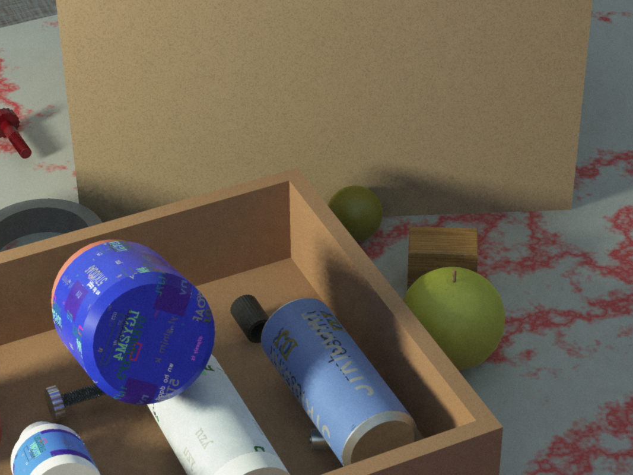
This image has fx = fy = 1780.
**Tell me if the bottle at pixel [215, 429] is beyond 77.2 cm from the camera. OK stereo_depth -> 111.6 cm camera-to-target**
yes

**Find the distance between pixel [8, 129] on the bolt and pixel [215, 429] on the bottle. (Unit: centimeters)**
43.5 cm

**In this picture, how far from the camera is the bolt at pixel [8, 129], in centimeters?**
144.8 cm

